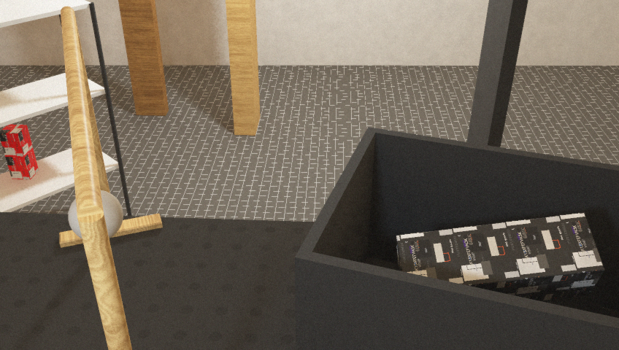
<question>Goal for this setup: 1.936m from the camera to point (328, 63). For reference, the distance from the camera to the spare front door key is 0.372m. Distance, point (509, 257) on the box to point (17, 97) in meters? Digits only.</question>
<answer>1.962</answer>
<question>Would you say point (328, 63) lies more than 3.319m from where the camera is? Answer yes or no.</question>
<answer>yes</answer>
